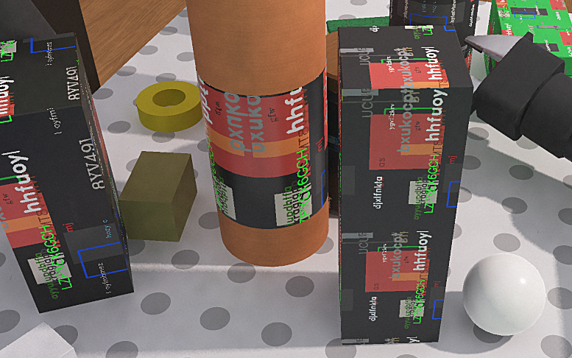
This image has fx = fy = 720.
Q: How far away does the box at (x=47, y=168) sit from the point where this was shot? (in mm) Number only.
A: 463
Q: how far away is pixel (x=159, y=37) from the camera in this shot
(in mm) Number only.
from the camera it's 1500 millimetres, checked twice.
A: 1500
